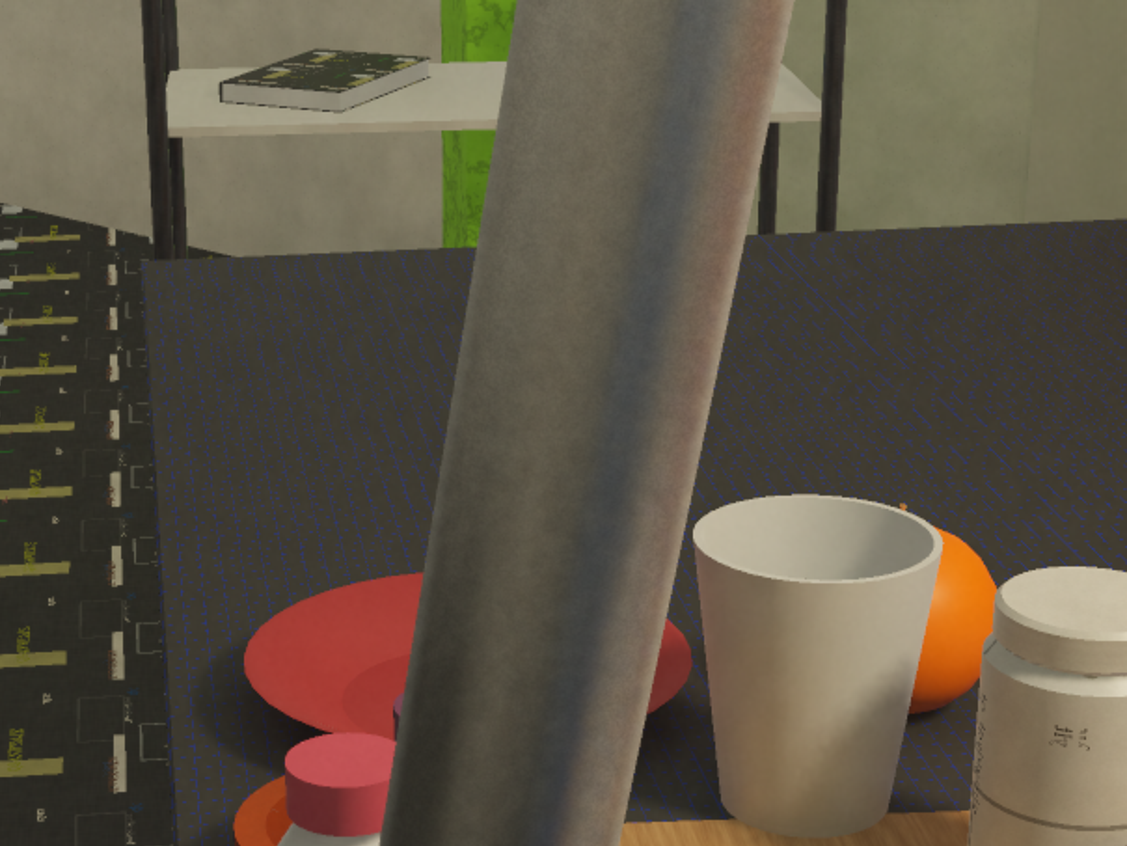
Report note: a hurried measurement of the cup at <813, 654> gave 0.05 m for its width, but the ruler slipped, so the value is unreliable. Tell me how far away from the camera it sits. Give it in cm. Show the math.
Real size ≈ 7.3 cm
Endpoints: (708, 667), (917, 667)
Size in pixels = 917 - 708 = 209 px
Focal length ≈ 2510 px
Distance from the camera = focal length · real size / size in pixels = 2510 · 7.3 / 209 = 87.7 cm
